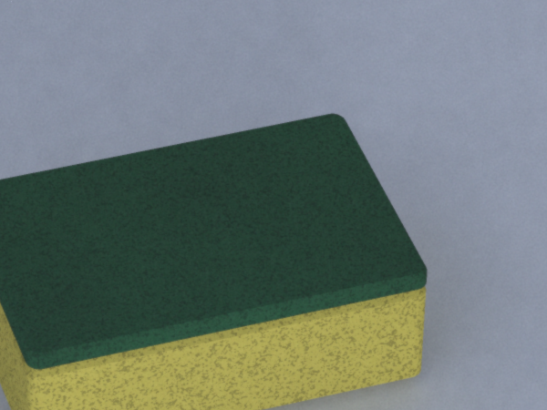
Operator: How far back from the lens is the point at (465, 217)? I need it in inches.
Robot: The camera sees the point at (465, 217) at a depth of 46.1 inches.
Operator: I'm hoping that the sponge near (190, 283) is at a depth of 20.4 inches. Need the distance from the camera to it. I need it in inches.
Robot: The sponge near (190, 283) is at a depth of 42.7 inches.
